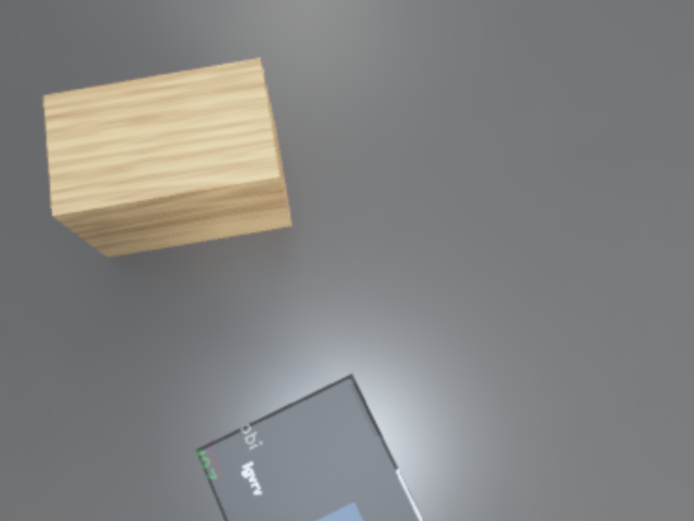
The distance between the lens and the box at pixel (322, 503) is 14.8 cm.
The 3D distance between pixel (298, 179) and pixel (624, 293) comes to 12 cm.
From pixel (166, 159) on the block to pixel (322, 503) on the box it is 11.2 cm.
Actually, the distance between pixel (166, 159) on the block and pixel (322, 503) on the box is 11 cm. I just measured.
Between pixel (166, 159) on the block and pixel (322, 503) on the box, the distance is 11 cm.
